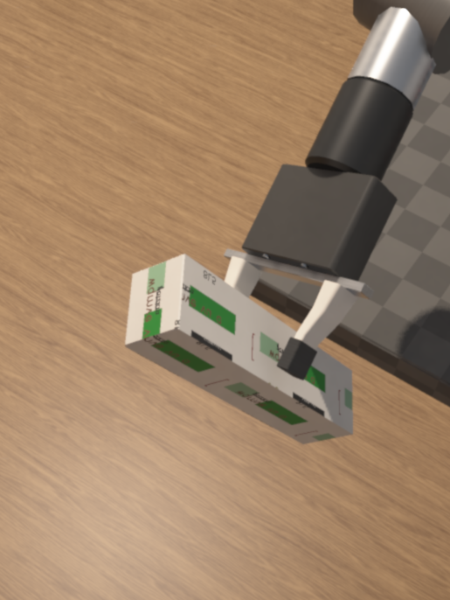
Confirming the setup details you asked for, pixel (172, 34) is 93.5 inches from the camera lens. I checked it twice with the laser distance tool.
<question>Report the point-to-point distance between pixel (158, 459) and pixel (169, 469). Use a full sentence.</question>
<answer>The Euclidean distance from pixel (158, 459) to pixel (169, 469) measures 1.2 inches.</answer>
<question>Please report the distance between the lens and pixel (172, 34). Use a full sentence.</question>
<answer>Pixel (172, 34) sits 93.5 inches from the camera.</answer>
